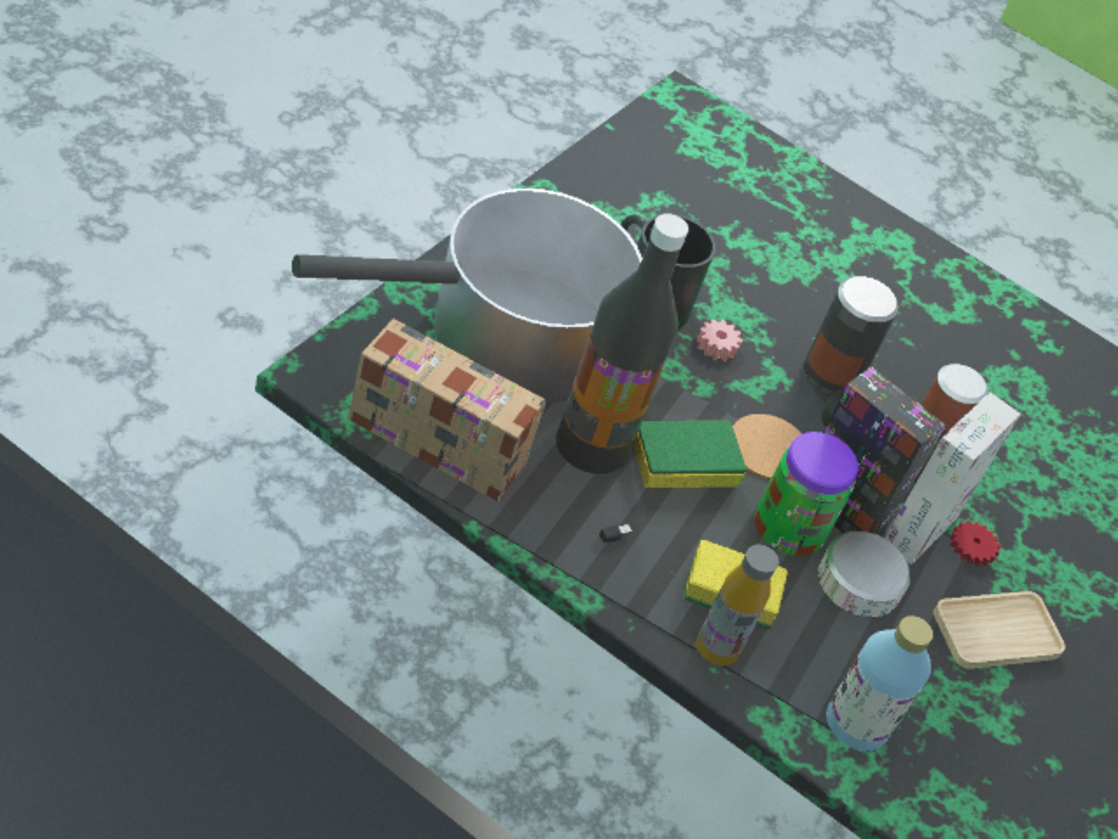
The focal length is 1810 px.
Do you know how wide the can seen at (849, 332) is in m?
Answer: It measures about 0.06m.
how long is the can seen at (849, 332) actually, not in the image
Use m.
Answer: 0.13m end to end.
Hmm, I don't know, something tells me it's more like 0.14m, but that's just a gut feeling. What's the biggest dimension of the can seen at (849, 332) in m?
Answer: It's about 0.13m long.
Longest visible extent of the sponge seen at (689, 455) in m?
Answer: 0.11m end to end.
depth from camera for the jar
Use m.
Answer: The depth is 1.71m.
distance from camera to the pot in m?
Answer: Somewhere near 1.96m.
